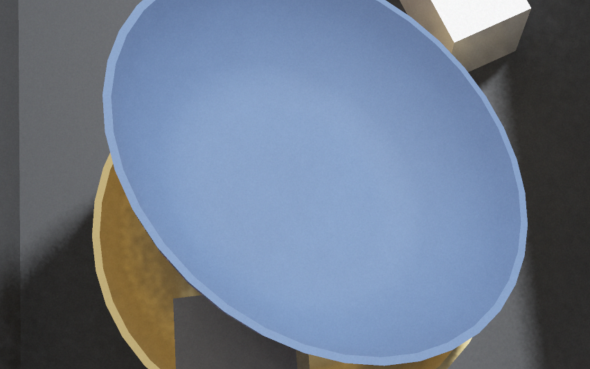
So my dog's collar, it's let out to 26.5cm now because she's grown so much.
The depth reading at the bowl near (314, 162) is 51.5cm.
